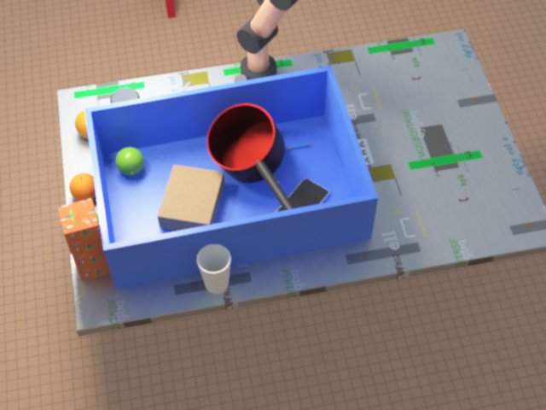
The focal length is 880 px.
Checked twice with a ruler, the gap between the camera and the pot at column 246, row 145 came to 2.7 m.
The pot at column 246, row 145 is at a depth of 2.7 m.
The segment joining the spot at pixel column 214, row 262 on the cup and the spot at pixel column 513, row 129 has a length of 1.8 m.
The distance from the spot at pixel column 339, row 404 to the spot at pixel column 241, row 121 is 1.1 m.
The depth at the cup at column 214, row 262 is 2.4 m.
